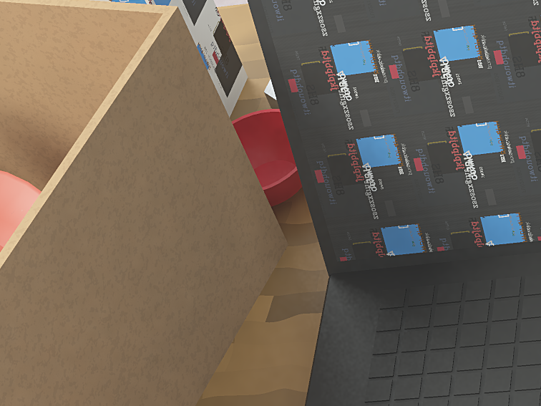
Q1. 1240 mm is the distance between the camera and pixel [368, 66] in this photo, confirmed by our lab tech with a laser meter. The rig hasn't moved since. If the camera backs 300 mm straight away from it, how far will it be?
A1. That comes to 1540 mm.

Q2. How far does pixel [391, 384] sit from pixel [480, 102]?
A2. I get 183 mm.

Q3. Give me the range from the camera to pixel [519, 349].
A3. The depth is 1226 mm.

